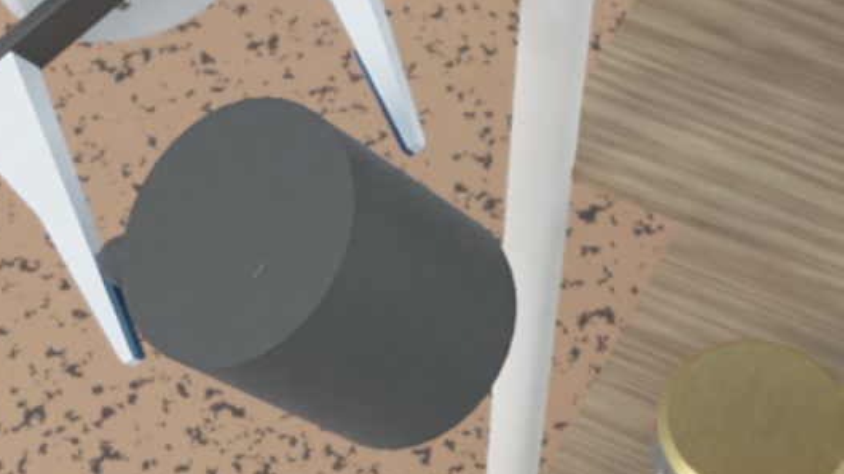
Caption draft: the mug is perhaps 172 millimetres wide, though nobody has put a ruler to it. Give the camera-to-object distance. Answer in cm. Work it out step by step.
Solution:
Physical size ≈ 6.6 cm
Opposite edges: (244, 394), (395, 167)
Size in the image = sqrt((395 - 244)^2 + (394 - 167)^2) = 273 px
Focal length ≈ 2060 px
Depth = focal length * physical size / size in the image = 2060 * 6.6 / 273 = 49.8 cm
